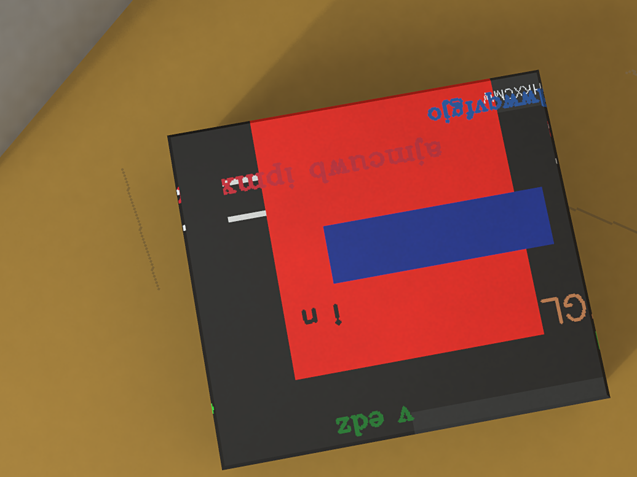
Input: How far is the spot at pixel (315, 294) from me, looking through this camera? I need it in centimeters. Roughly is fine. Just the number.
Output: 26
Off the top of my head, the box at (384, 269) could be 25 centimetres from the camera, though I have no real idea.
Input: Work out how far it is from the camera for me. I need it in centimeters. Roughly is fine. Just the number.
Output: 26
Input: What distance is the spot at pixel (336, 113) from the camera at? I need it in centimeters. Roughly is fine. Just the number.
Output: 27
